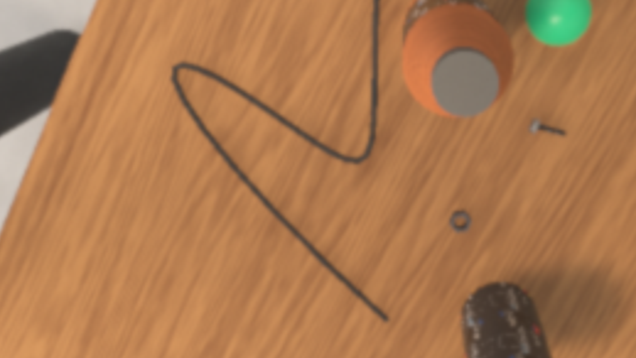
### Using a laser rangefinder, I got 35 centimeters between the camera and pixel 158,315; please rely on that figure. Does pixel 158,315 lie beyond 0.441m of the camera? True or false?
false

